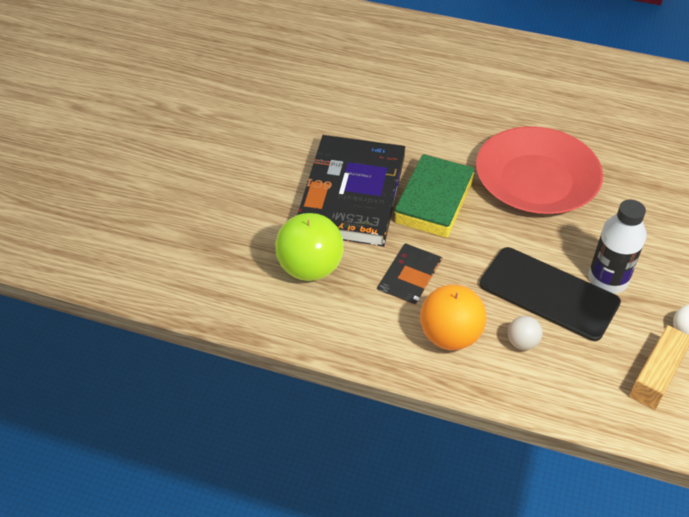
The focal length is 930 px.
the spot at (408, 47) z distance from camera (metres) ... 1.47
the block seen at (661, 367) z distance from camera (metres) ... 1.03
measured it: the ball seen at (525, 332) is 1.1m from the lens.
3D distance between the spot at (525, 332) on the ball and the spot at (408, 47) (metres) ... 0.61
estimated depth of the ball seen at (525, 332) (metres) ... 1.1
